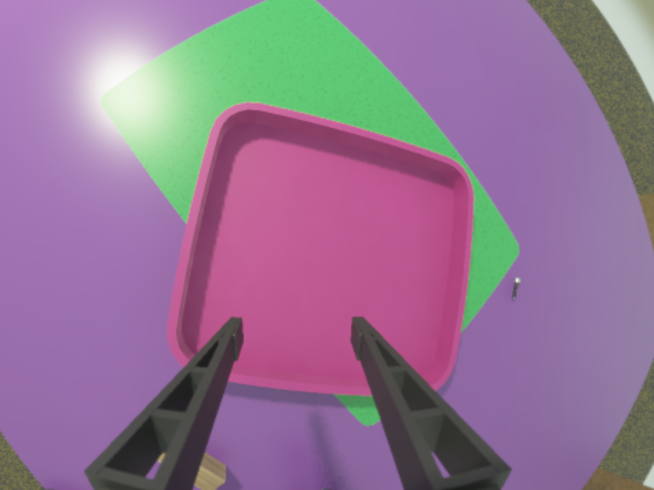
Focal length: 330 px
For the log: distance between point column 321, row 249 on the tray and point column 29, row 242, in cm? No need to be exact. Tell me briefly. Around 27 centimetres, point to point.
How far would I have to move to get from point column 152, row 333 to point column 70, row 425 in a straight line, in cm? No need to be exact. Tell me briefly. It comes to 13 centimetres.
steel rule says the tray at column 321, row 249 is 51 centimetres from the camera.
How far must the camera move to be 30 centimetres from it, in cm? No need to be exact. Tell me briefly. That would be 21 centimetres.
